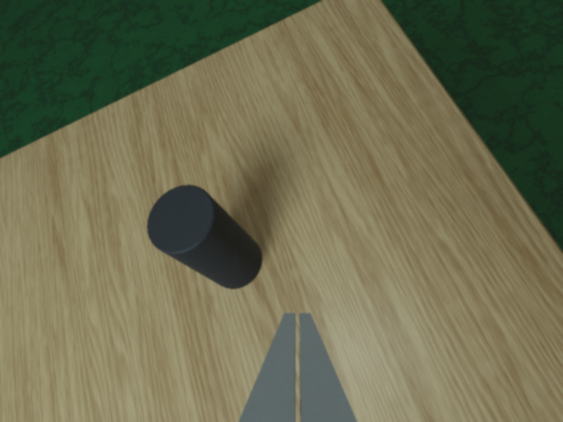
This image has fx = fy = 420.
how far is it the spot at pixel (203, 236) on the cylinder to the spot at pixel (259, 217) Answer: 9.7 centimetres.
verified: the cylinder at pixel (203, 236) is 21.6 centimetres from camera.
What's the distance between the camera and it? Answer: 21.6 centimetres.
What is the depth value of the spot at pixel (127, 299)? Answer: 31.2 centimetres.
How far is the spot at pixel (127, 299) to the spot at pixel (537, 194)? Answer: 88.6 centimetres.
